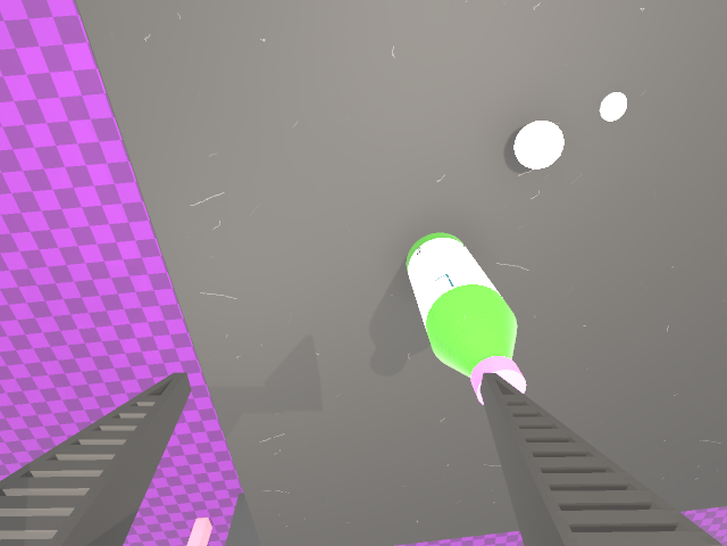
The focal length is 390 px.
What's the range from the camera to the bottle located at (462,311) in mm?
266 mm
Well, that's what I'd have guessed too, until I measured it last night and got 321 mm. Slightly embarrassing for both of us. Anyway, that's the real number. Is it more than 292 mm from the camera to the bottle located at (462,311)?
yes
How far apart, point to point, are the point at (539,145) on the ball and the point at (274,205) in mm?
286 mm
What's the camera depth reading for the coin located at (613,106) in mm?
411 mm
